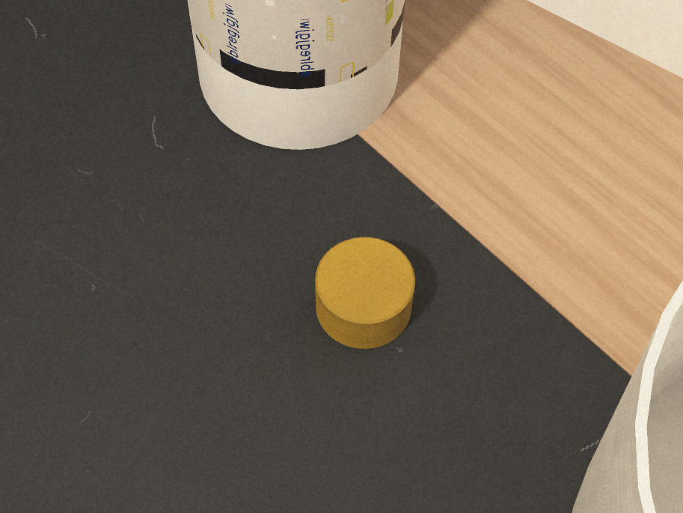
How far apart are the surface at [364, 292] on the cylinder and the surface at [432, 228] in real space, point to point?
0.056 m.
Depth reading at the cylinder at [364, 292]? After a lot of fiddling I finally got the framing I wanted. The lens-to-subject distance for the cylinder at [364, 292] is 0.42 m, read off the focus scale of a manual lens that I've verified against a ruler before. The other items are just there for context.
0.42 m.
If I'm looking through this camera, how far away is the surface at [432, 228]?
0.461 m.
